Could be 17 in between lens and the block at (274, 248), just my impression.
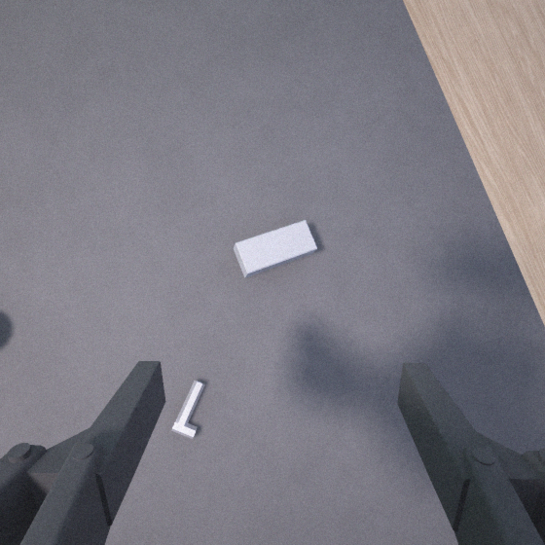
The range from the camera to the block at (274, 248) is 10.5 in.
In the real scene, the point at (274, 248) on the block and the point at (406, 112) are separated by 7.6 in, point to point.
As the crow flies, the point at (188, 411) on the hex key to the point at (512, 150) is 62.8 in.
